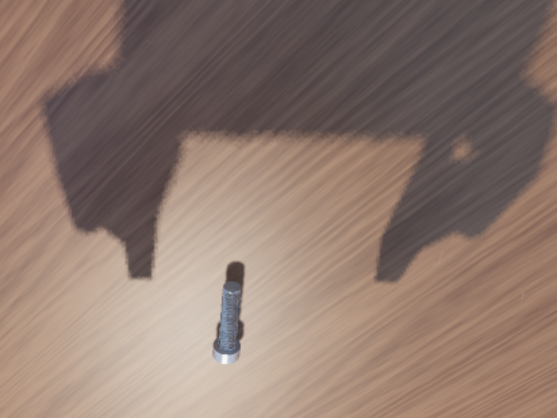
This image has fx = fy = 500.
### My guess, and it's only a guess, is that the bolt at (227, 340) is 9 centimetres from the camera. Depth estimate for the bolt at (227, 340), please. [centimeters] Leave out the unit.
16.2

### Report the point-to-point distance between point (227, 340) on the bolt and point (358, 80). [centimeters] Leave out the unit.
9

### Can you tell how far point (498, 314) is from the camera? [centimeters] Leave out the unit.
16.8

